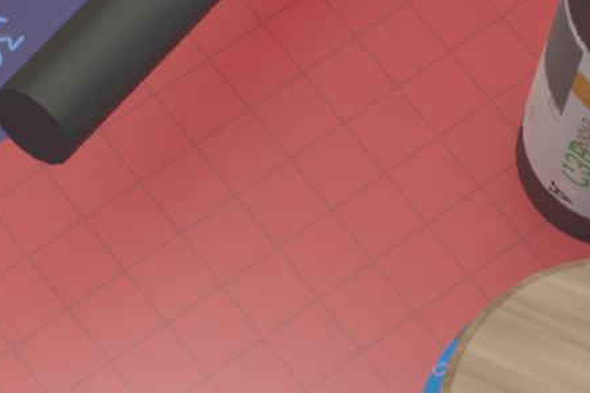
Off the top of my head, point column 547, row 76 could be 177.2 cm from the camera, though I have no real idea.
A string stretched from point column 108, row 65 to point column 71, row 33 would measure 1.1 cm.
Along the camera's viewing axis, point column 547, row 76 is 74 cm out.
